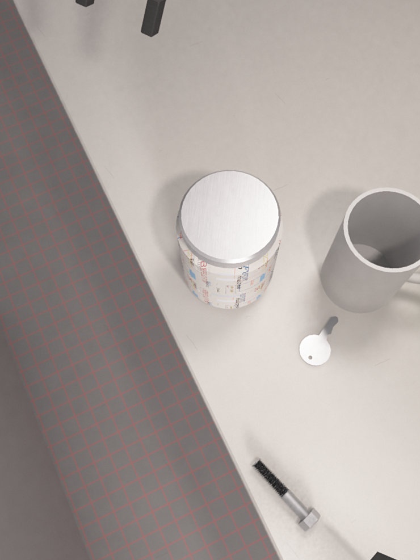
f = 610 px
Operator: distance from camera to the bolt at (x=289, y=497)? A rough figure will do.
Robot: 49 centimetres
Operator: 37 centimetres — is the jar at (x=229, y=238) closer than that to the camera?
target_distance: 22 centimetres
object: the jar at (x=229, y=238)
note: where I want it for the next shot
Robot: no
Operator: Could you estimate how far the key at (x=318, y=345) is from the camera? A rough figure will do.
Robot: 54 centimetres
